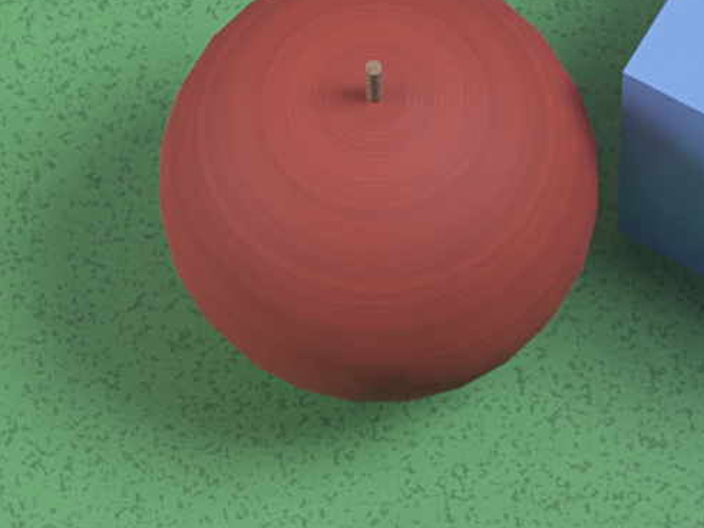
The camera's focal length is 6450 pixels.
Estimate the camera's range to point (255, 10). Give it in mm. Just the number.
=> 1024
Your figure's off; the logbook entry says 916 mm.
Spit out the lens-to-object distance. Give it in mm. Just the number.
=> 916
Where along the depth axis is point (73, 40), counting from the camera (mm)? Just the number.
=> 968
